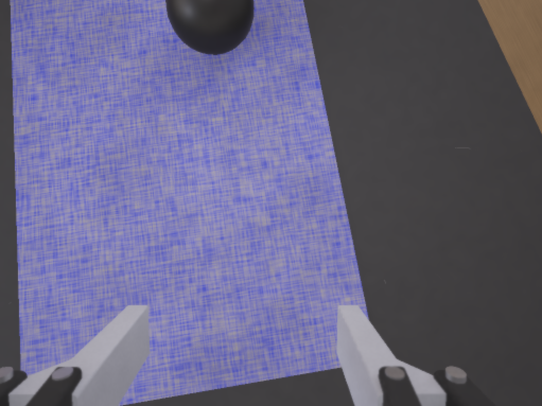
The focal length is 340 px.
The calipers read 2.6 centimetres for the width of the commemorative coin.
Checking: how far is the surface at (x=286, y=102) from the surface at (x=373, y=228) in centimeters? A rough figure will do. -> 12
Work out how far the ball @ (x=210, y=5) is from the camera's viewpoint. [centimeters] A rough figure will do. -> 21
